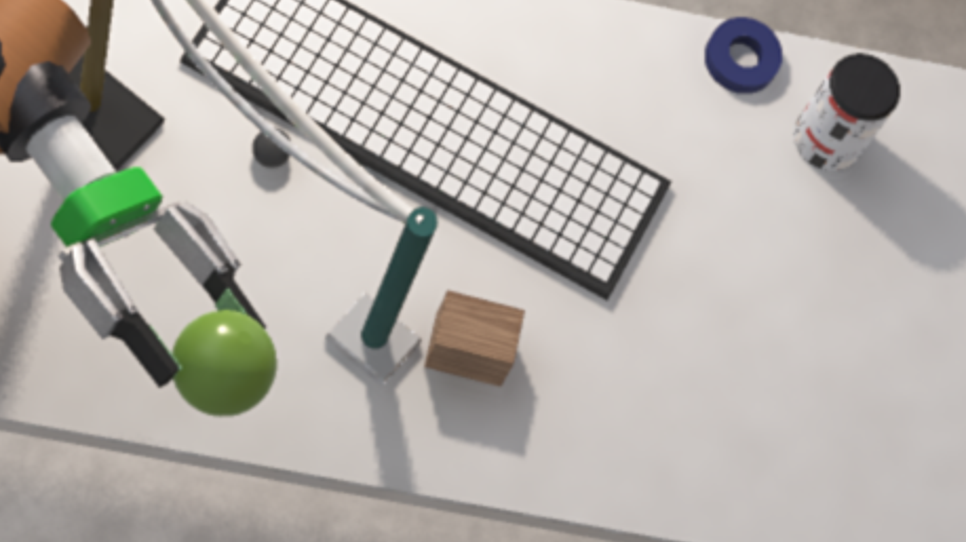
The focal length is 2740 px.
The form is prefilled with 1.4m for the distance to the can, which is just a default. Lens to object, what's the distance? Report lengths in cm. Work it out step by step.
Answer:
Real span ≈ 6.4 cm
Opposite edges: (818, 90), (875, 133)
Span in the image = √((875 − 818)² + (133 − 90)²) = 71 px
Depth = focal length × real span ÷ span in the image = 2740 × 6.4 ÷ 71 = 247.0 cm
